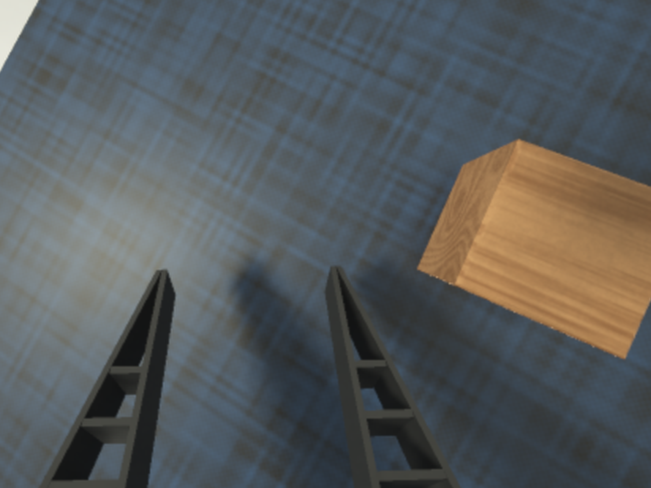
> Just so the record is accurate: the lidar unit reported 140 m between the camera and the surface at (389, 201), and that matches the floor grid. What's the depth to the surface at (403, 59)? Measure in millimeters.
139 millimetres
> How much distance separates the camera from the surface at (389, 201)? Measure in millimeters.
It looks closer to 141 millimetres, so I'd double-check that 140 m.
